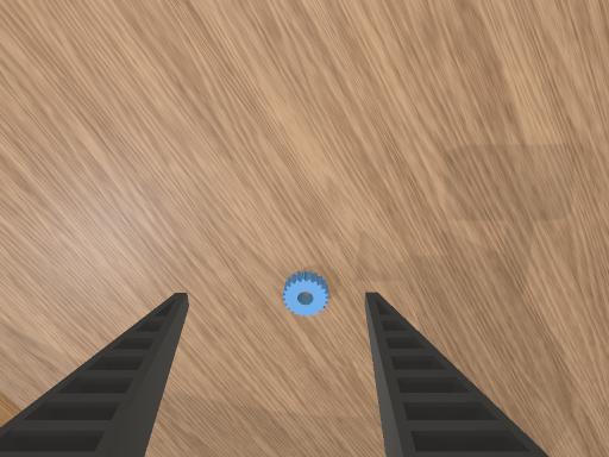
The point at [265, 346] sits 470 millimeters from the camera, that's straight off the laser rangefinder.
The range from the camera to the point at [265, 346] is 470 millimeters.
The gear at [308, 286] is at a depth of 414 millimeters.
